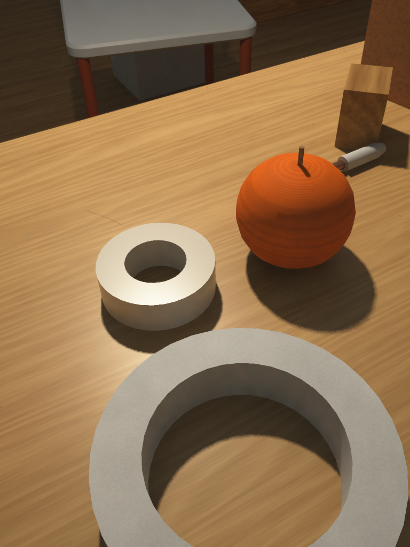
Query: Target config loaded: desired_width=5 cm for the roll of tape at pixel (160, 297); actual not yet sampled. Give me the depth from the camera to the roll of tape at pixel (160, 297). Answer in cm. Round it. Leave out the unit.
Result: 25
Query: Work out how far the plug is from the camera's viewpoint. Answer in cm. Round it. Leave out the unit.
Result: 35
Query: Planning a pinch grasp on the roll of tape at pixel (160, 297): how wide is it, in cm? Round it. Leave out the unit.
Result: 6
